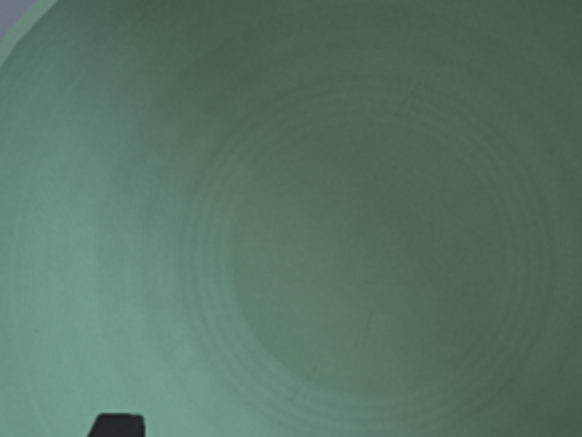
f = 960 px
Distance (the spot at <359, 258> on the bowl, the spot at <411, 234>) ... 1.5 cm
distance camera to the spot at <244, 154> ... 26 cm
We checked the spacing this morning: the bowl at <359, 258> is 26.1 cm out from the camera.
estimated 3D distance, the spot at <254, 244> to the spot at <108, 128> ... 5.1 cm
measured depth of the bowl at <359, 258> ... 26.1 cm
